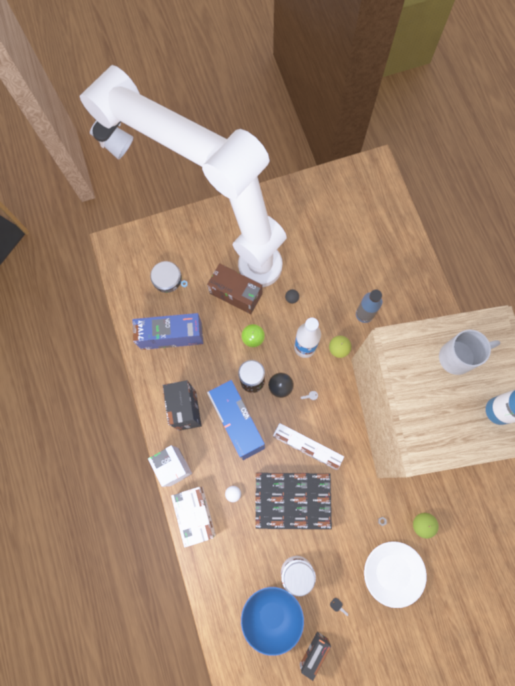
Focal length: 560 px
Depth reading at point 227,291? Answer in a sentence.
In camera coordinates, point 227,291 has a depth of 147.5 cm.
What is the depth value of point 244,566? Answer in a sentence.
The distance from the camera to point 244,566 is 138.6 cm.
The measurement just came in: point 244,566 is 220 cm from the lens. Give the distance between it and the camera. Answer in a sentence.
In camera coordinates, point 244,566 has a depth of 220 cm.
